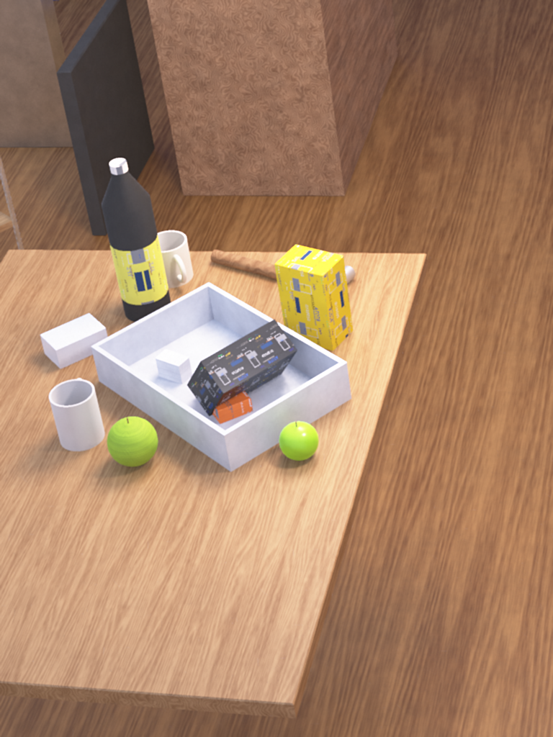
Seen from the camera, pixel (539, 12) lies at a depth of 19.6 ft.
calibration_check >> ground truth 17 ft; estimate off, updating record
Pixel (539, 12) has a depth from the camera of 17 ft.
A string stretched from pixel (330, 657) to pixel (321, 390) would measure 2.5 ft.
